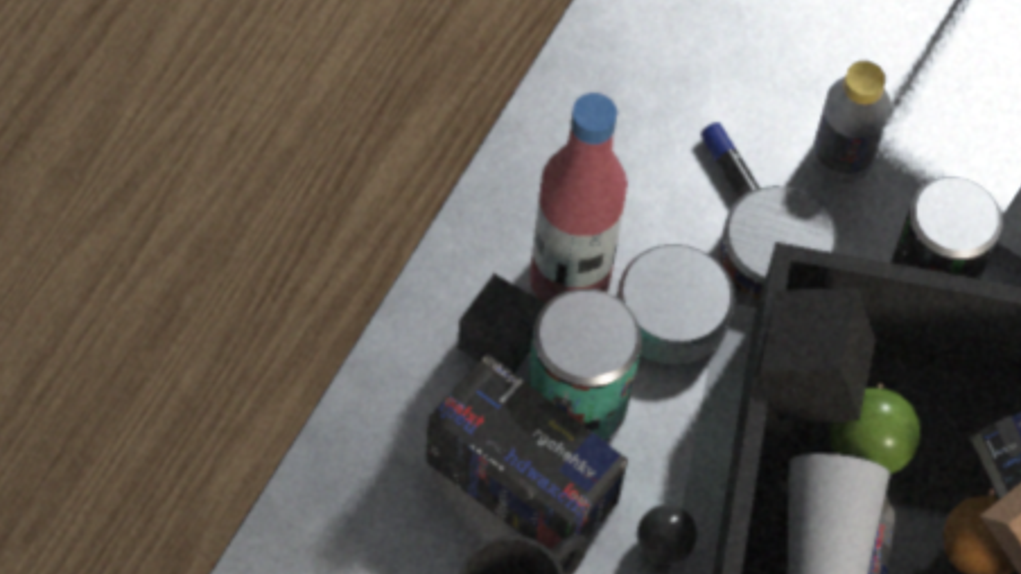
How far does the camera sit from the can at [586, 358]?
1.97 m

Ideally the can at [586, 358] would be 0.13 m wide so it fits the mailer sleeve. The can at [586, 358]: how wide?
0.07 m

